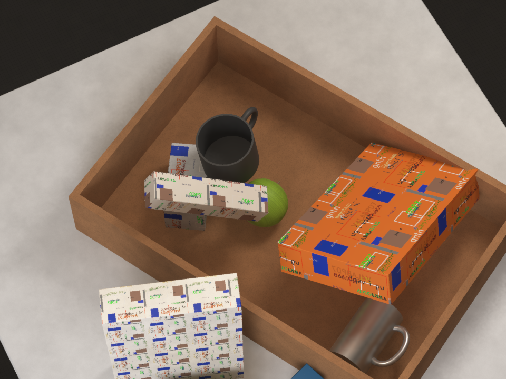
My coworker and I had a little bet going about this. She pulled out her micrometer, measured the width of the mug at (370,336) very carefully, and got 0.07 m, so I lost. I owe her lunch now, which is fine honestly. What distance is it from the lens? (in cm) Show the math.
Physical span = 7.0 cm (your figure)
Endpoints: (350, 320), (401, 356)
Apparent span = √((401 - 350)² + (356 - 320)²) = 62 px
Focal length ≈ 1730 px
Distance = focal length · physical span / apparent span = 1730 · 7.0 / 62 = 195.3 cm
